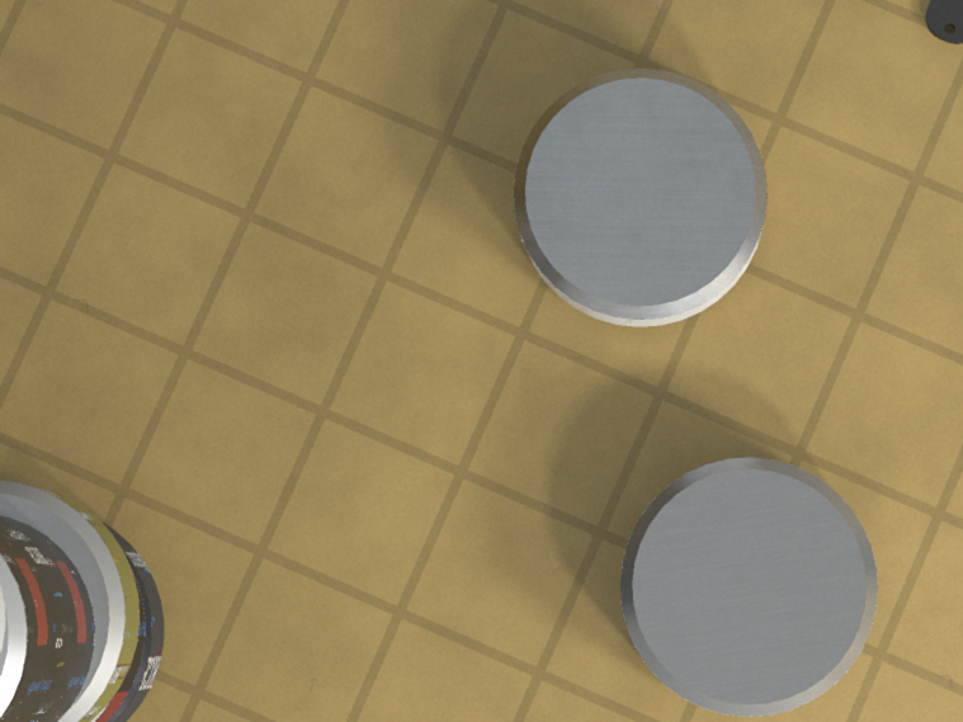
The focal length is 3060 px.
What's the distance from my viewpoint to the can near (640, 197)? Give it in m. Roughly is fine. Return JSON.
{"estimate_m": 1.02}
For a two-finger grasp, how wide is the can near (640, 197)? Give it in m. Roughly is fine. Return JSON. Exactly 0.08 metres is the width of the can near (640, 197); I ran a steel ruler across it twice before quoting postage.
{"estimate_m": 0.08}
